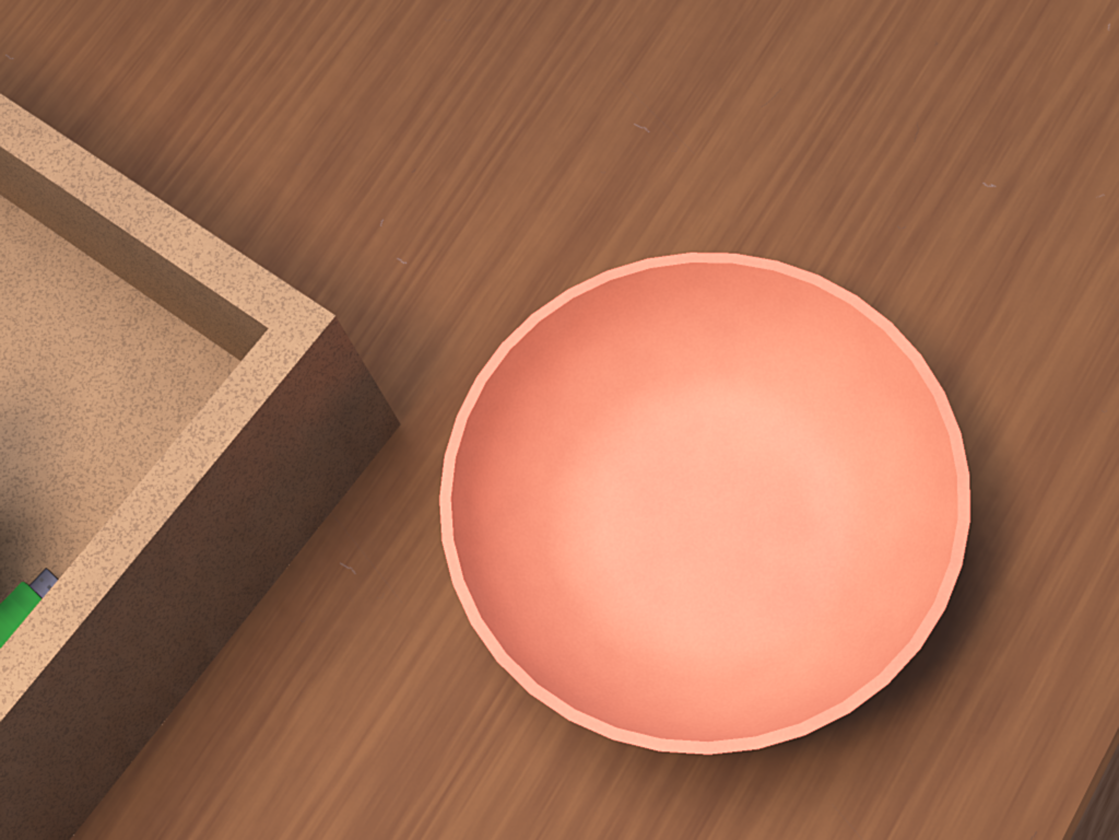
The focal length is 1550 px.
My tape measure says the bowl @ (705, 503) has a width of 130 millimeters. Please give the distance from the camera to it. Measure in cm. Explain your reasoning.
Physical size = 13.0 cm (from the question)
Opposite edges: (522, 686), (887, 321)
Size in pixels = √((887 − 522)² + (686 − 321)²) = 516 px
Distance = focal length × physical size ÷ size in pixels = 1550 × 13.0 ÷ 516 = 39.1 cm
